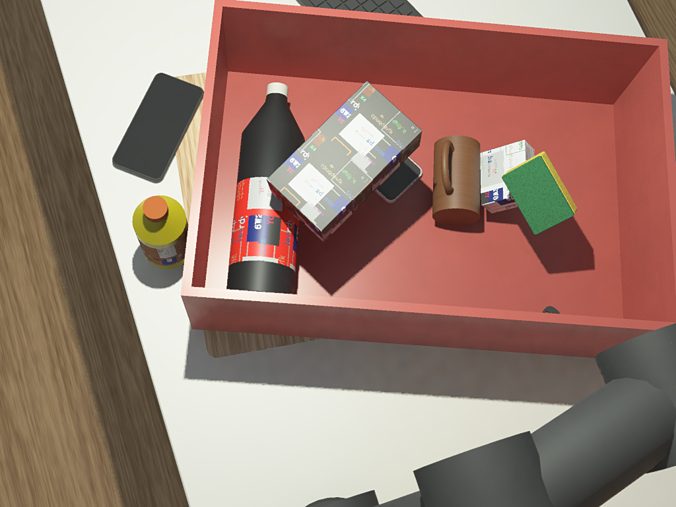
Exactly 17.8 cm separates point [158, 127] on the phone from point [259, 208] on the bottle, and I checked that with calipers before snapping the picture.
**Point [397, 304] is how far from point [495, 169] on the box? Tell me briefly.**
23.5 cm

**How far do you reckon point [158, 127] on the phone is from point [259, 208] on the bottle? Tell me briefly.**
Based on your figure, 17.8 cm.

